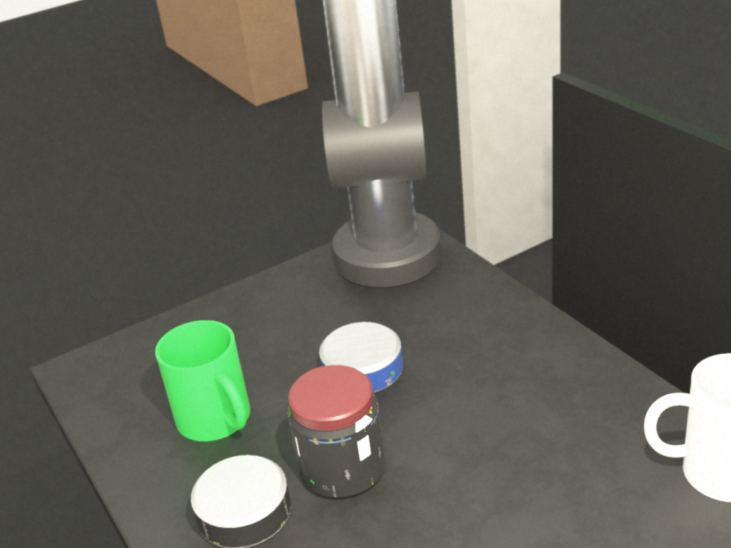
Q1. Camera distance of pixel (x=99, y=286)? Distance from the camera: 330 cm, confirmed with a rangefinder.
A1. 330 cm

